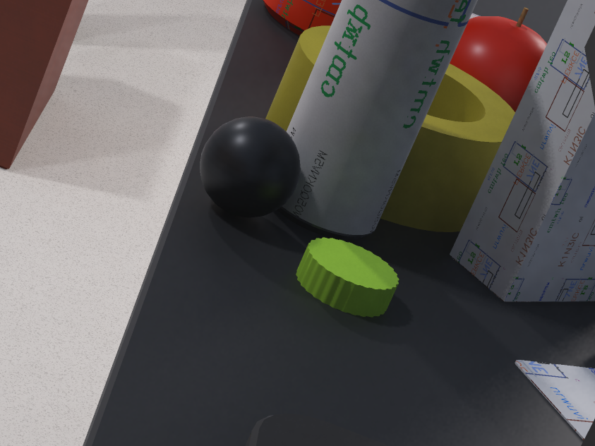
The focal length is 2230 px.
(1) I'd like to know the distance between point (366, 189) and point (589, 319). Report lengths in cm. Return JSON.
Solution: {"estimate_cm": 12.4}
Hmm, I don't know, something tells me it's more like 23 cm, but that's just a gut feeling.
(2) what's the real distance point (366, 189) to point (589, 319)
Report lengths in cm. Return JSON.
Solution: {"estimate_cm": 12.4}
